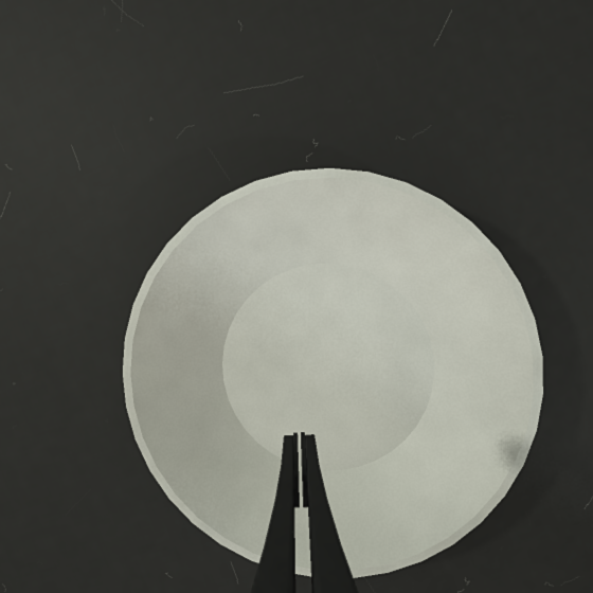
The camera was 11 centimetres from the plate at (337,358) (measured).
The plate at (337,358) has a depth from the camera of 11 centimetres.
